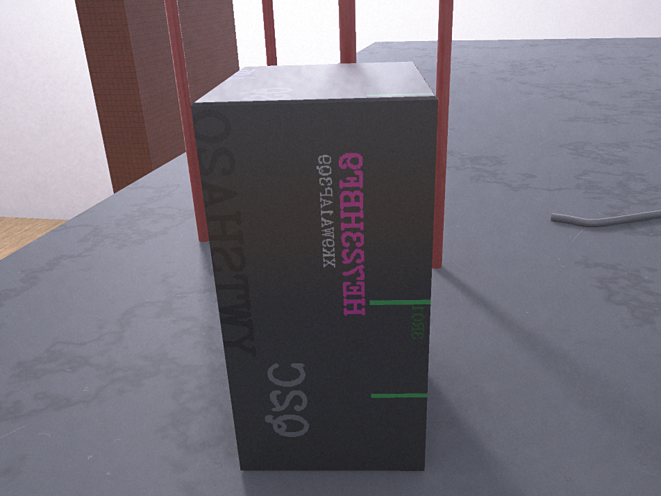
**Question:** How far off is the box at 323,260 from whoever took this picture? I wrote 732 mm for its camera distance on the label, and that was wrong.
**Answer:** 170 mm

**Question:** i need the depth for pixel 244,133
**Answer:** 155 mm

